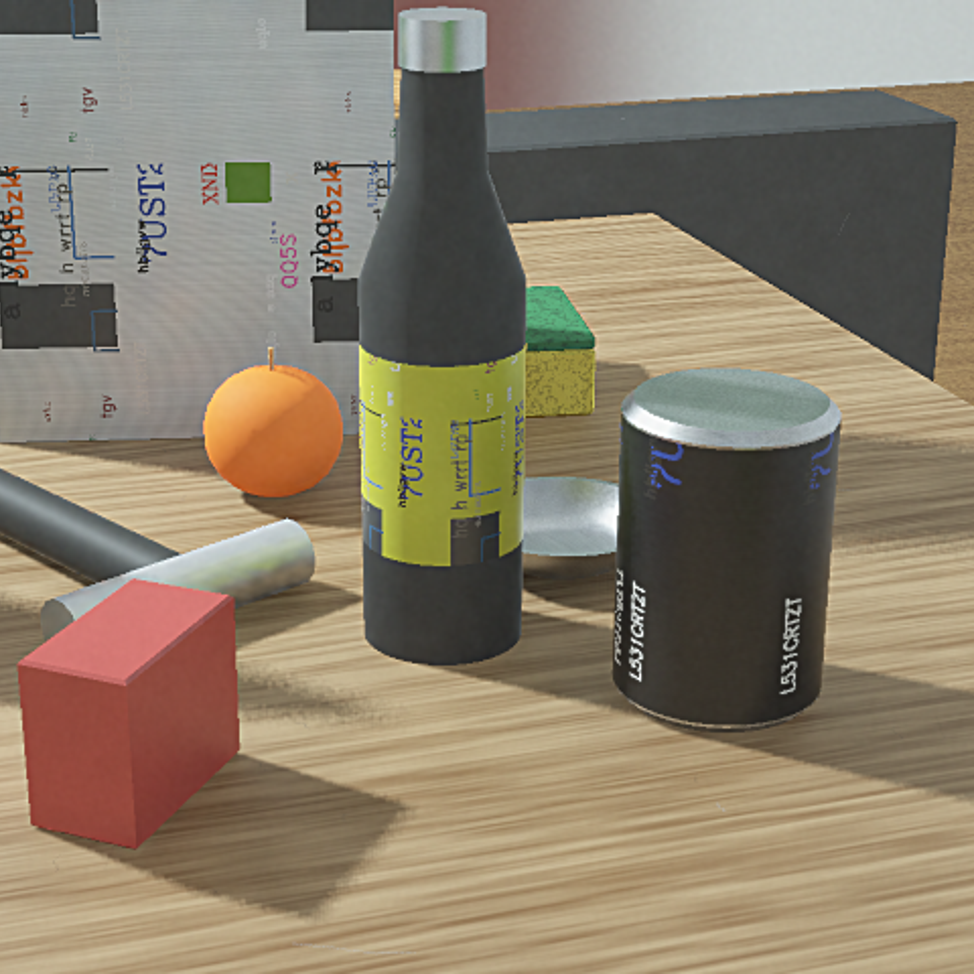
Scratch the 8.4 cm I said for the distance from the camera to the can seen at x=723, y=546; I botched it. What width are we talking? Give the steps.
Depth ≈ 69.5 cm
Opposite edges: (617, 544), (830, 556)
Span in pixels = √((830 − 617)² + (556 − 544)²) = 213 px
Focal length ≈ 2050 px
True span = depth × span in pixels ÷ focal length = 69.5 × 213 ÷ 2050 = 7.2 cm
